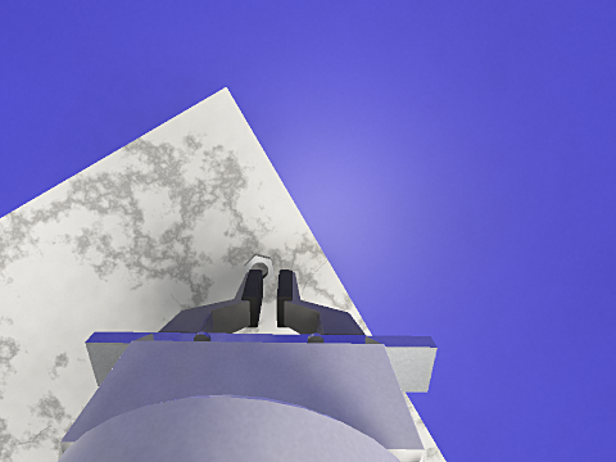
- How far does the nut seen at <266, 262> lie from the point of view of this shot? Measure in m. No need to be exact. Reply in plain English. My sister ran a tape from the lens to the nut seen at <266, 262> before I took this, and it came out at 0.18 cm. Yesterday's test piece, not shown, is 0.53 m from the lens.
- About 0.18 m, going by the photo. Is 0.18 cm a typo?
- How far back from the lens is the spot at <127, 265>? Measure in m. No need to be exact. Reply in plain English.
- The depth is 0.17 m.
